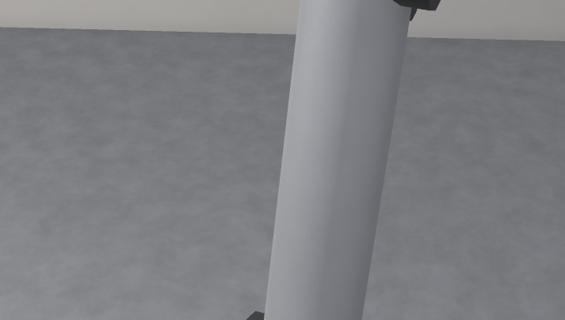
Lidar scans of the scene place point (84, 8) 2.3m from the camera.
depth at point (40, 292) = 1.6m.
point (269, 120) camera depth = 2m.
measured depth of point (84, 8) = 2.3m.
